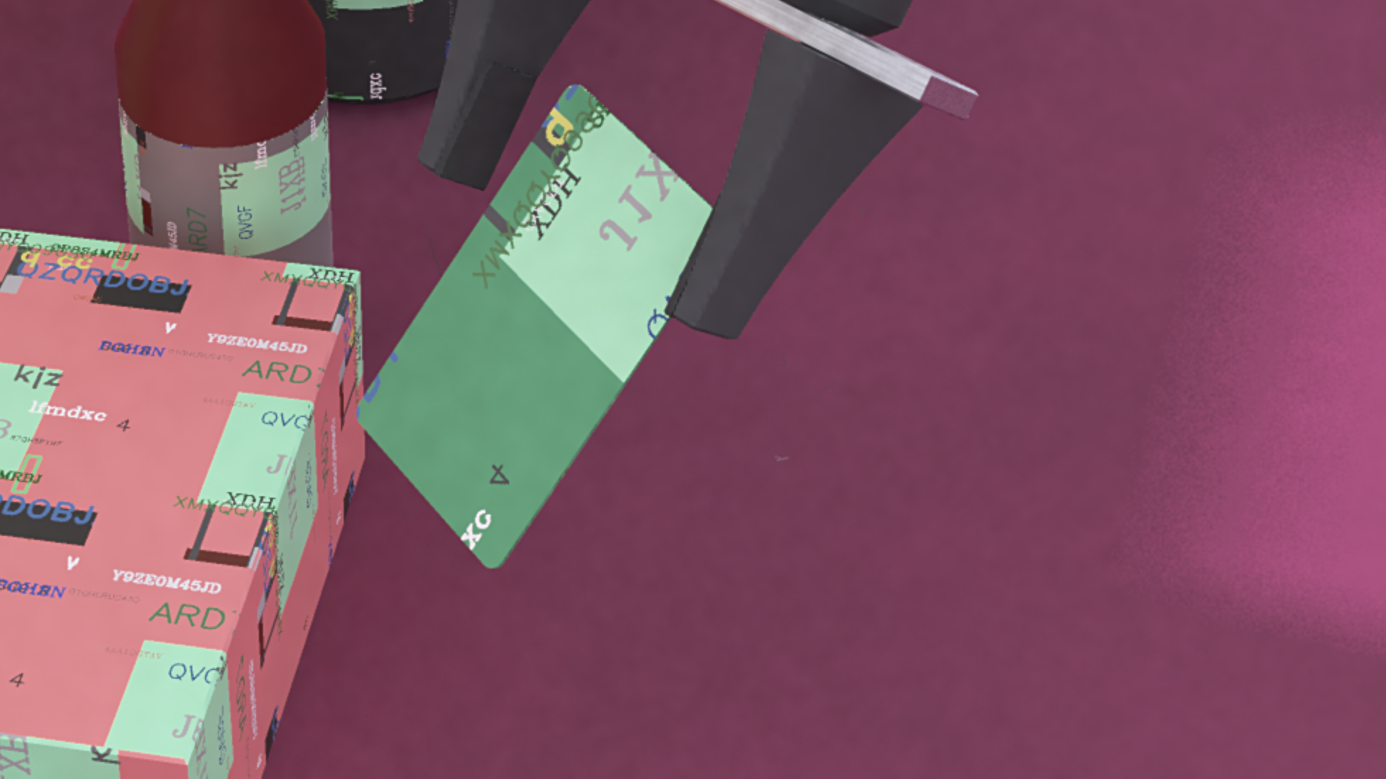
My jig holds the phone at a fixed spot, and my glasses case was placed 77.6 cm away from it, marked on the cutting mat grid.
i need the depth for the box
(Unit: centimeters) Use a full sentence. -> The range from the camera to the box is 69.2 cm.
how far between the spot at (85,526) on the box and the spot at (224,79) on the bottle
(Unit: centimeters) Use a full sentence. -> As the crow flies, the spot at (85,526) on the box to the spot at (224,79) on the bottle is 12 cm.
